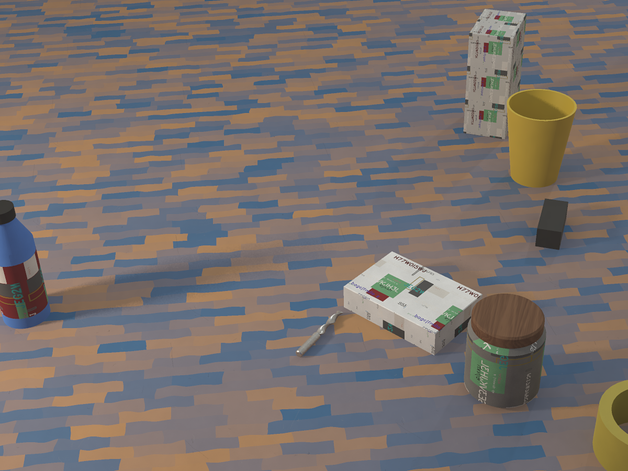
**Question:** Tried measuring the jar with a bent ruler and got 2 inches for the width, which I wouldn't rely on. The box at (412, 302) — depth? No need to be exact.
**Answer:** 44 inches

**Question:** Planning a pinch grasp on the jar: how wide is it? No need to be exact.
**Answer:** 3 inches

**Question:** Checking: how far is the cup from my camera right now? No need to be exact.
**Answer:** 51 inches

